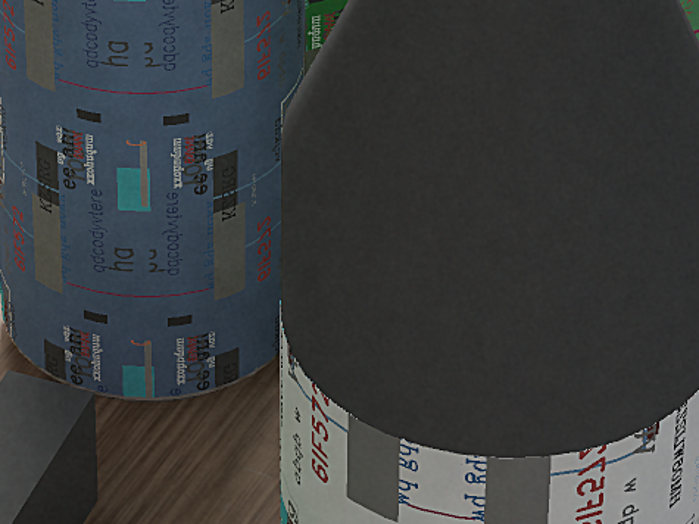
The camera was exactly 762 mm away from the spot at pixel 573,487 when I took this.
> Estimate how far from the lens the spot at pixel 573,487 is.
762 mm
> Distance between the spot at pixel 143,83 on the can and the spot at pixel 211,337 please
71 mm
